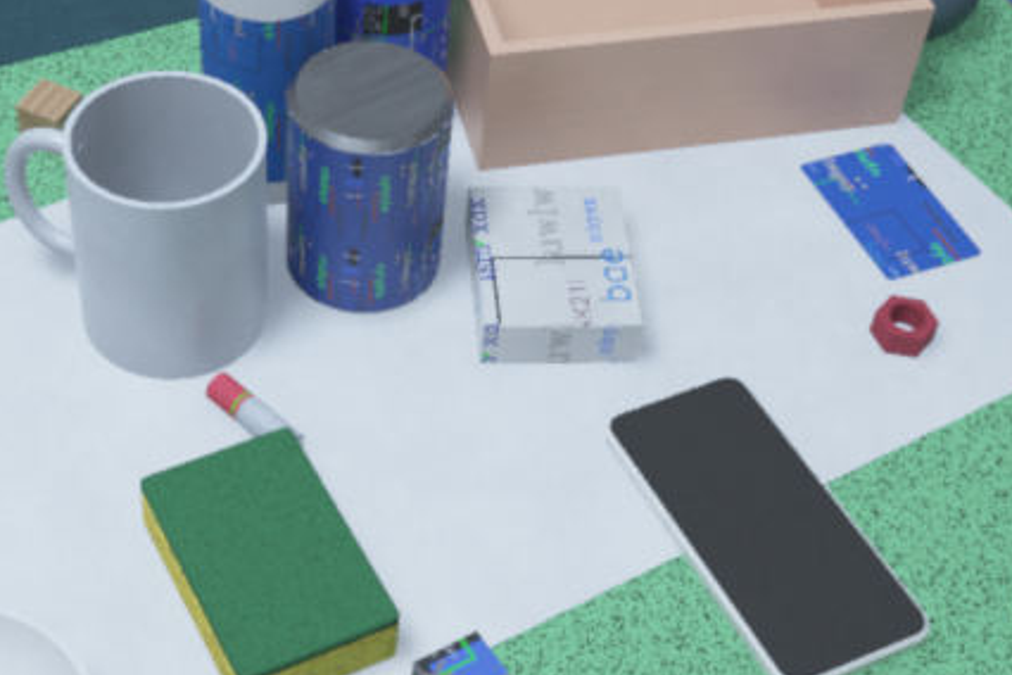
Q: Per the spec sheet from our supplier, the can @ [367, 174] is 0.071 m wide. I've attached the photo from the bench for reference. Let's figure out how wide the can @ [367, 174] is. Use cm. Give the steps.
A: Actual size ≈ 7.1 cm (as stated)
There's nothing to calculate: the width is 7.1 cm.
